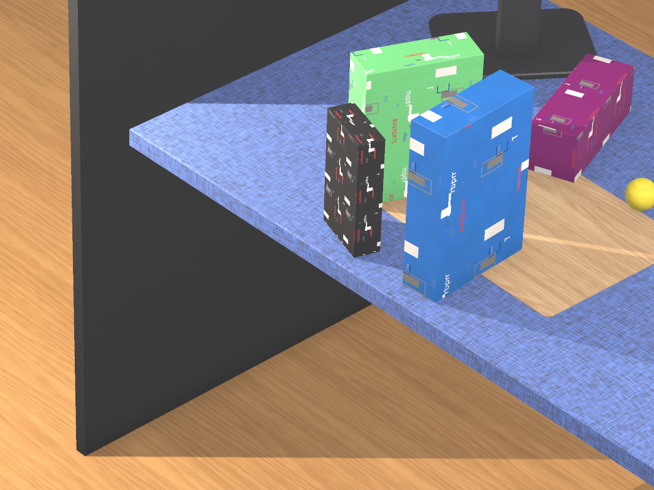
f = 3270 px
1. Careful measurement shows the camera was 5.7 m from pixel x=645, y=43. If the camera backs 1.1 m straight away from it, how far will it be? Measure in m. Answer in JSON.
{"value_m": 6.8}
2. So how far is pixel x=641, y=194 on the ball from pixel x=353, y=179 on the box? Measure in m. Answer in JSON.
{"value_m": 0.4}
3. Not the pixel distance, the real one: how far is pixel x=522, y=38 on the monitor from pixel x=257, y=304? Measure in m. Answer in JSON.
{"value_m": 0.6}
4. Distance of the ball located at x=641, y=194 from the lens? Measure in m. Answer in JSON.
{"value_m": 4.2}
